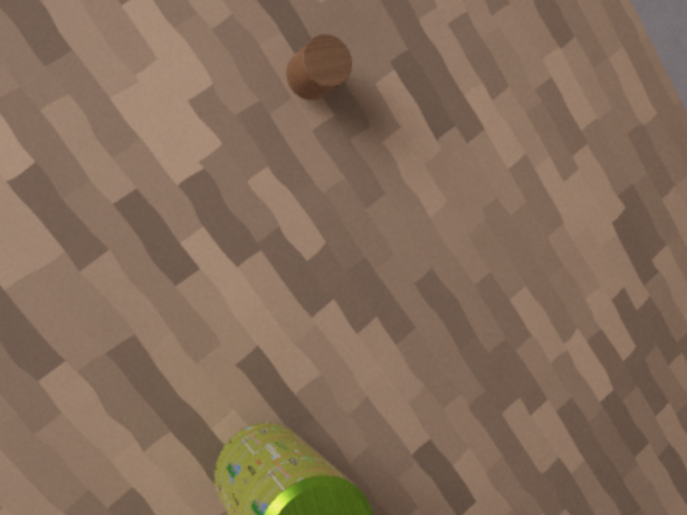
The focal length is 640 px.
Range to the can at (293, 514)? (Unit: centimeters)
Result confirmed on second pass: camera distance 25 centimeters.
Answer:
The depth is 25 cm.
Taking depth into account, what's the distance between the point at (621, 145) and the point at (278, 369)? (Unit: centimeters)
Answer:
I get 27.3 cm.
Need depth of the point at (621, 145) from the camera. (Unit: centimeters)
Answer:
The camera is 43.2 cm from the point at (621, 145).
